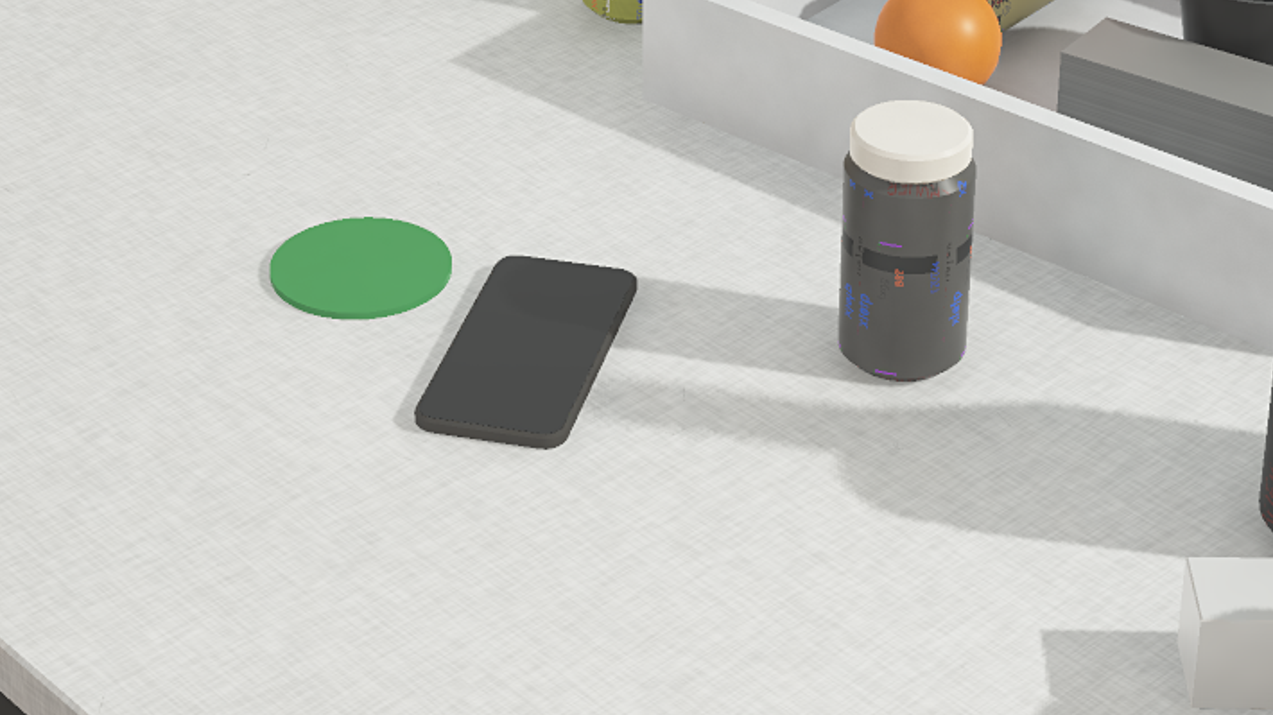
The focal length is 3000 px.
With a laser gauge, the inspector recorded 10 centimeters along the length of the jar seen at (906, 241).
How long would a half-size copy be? 5 centimeters
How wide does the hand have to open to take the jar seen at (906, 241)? 4 centimeters
